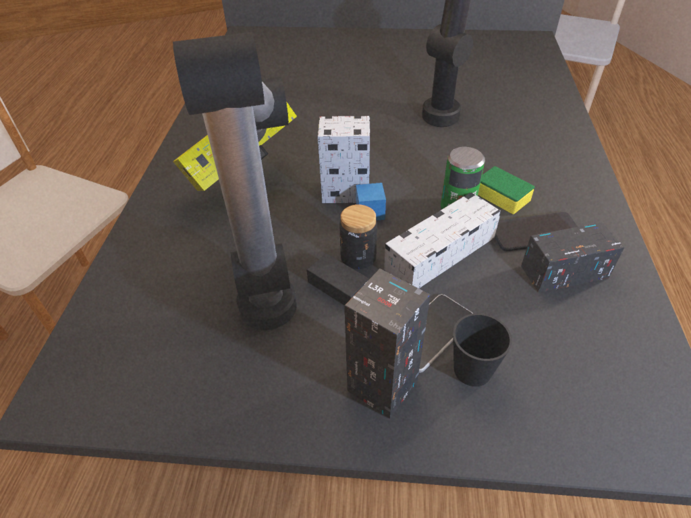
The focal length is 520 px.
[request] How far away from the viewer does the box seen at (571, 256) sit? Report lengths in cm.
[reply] 82.5
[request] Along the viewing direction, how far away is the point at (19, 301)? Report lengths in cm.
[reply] 192.8
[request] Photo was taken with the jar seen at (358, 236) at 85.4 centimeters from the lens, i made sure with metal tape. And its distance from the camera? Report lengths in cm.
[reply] 85.4
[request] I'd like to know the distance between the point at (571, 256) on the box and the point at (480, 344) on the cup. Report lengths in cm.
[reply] 21.1
